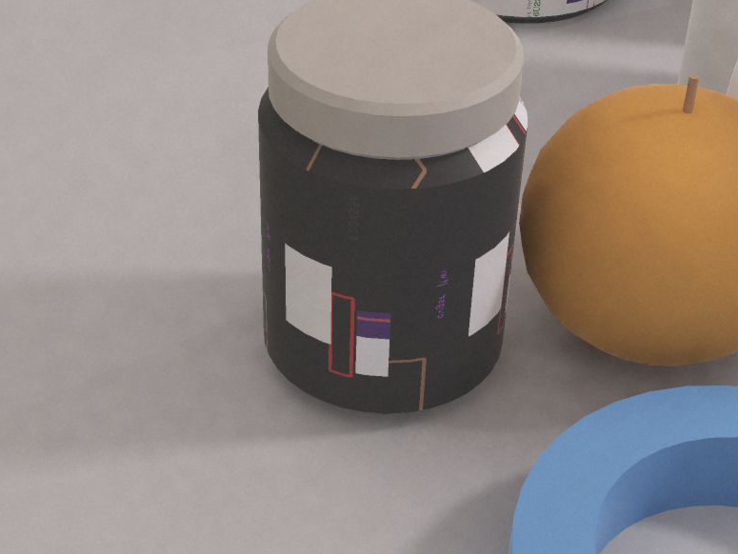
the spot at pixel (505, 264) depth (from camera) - 35.5 centimetres.
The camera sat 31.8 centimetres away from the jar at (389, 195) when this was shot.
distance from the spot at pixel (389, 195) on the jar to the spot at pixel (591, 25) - 25.2 centimetres.
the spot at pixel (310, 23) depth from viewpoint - 33.6 centimetres.
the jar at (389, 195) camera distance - 31.8 centimetres.
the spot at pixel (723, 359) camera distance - 39.1 centimetres.
